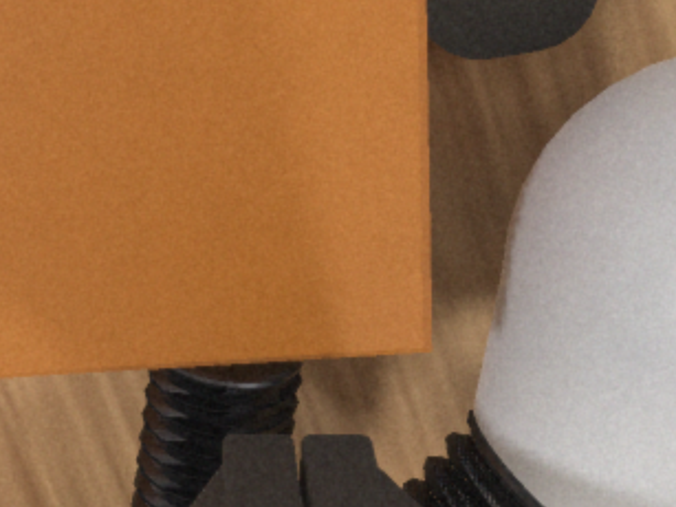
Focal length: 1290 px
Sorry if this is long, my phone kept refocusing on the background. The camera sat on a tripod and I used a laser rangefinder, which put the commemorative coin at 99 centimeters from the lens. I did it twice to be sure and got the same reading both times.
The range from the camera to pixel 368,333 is 13.5 centimeters.
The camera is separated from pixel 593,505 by 14.7 centimeters.
